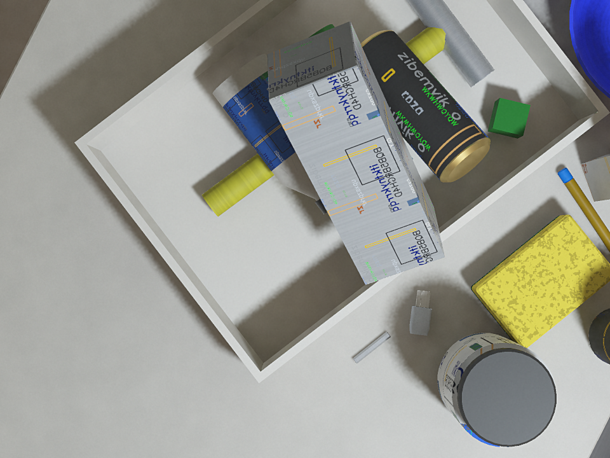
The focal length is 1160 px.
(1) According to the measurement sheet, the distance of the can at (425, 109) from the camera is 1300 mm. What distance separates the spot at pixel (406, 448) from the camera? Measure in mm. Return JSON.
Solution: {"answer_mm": 1466}
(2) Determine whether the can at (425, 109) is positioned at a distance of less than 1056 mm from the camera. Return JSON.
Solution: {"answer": false}
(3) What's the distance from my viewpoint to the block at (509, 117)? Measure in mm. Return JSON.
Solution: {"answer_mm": 1428}
